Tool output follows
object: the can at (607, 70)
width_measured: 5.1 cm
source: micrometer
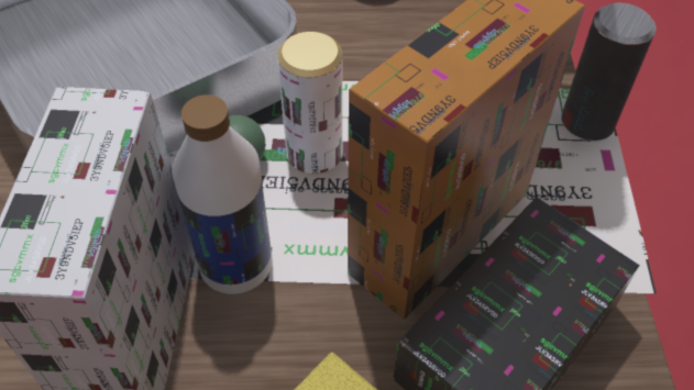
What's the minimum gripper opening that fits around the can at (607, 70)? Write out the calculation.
True span = 5.1 cm, as given
So the width is 5.1 cm.
